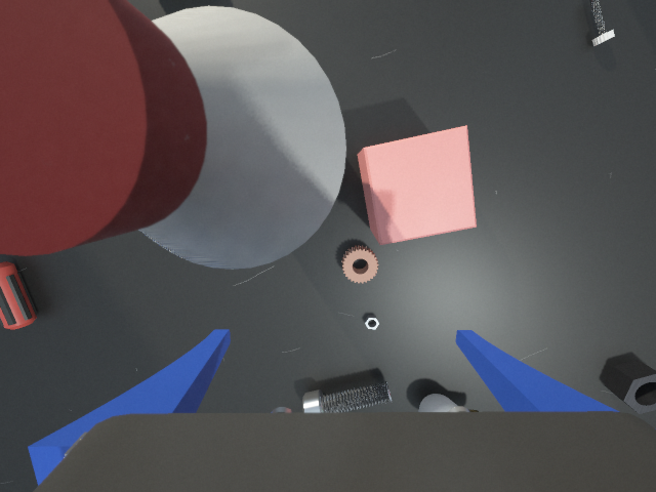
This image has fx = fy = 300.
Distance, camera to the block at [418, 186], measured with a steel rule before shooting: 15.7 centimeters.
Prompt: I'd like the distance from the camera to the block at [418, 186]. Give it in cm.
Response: 15.7 centimeters

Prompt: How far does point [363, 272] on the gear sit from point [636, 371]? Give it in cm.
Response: 22.3 centimeters

